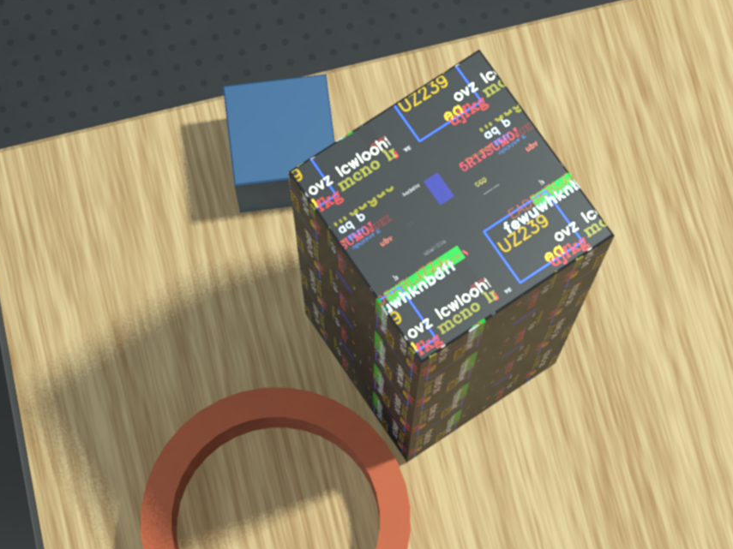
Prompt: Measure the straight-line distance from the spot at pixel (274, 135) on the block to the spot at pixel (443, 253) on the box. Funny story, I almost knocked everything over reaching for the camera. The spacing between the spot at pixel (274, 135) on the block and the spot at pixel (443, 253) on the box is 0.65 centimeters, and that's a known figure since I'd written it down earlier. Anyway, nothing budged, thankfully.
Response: Roughly 18.5 centimeters. The 0.65 centimeters figure must have the wrong number or unit.

